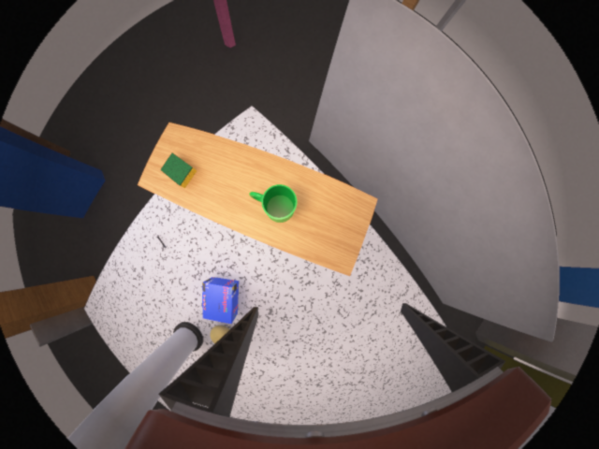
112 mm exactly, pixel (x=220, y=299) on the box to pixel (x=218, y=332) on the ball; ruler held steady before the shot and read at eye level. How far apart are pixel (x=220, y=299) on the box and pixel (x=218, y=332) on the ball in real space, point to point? 112 mm
